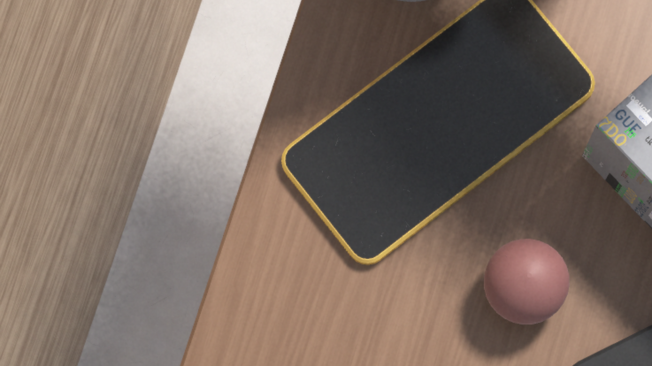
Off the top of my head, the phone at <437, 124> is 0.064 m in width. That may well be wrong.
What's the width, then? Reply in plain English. Probably around 0.076 m.
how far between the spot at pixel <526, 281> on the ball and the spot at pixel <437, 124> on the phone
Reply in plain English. About 0.103 m, straight-line.
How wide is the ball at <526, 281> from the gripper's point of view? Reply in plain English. 0.042 m or so.
